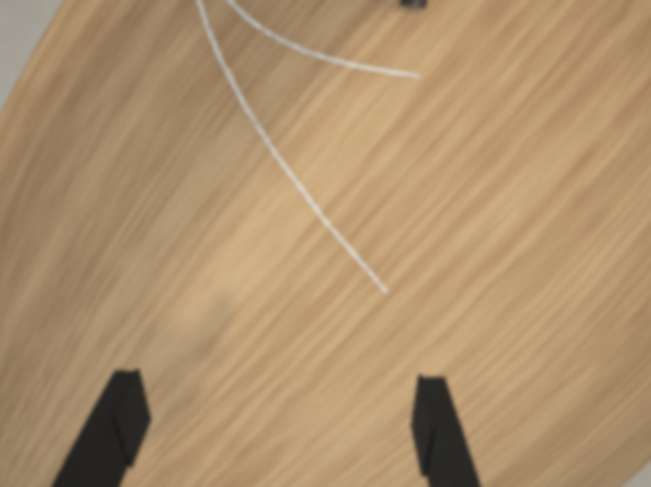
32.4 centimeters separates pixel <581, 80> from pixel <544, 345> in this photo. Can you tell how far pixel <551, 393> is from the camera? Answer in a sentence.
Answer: Pixel <551, 393> has a depth from the camera of 59.8 centimeters.
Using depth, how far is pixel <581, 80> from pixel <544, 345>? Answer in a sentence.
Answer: In the real scene, pixel <581, 80> and pixel <544, 345> are separated by 32.4 centimeters, point to point.
